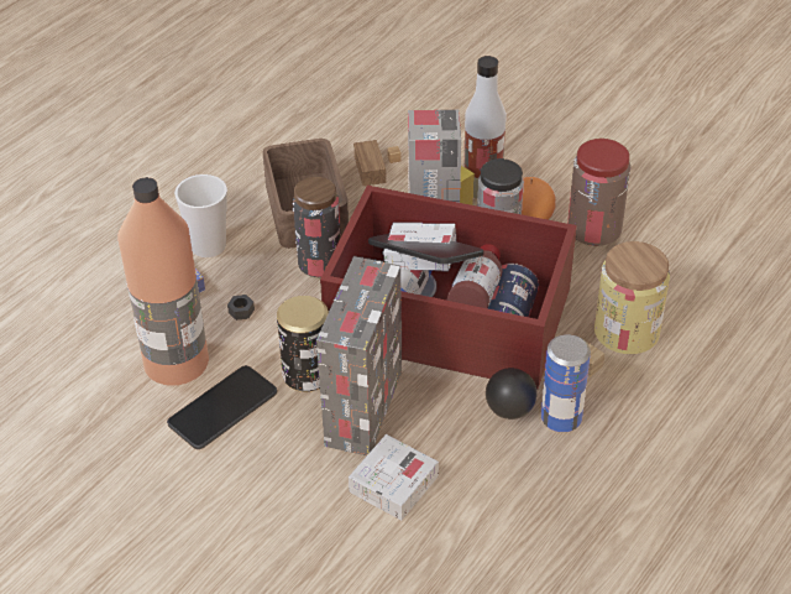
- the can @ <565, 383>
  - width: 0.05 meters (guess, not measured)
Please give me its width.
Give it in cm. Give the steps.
Distance ≈ 174.3 cm
Edge pixels: (544, 381), (585, 386)
Size in the image = sqrt((585 - 544)^2 + (386 - 381)^2) = 41 px
Focal length ≈ 1400 px
Real size = distance * size in the image / focal length = 174.3 * 41 / 1400 = 5.1 cm
